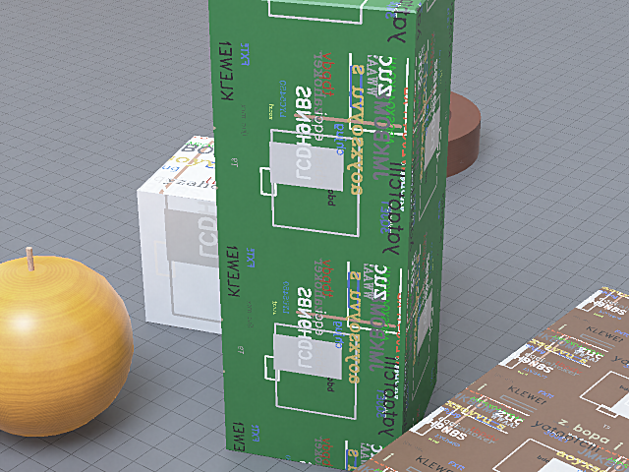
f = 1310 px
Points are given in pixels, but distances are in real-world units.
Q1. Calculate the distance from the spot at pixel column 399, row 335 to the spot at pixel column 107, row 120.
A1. About 0.434 metres

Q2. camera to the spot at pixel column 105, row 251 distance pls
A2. About 0.717 metres

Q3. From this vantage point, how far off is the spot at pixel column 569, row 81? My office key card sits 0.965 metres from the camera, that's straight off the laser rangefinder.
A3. About 0.952 metres

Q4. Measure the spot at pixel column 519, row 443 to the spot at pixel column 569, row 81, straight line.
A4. About 0.537 metres

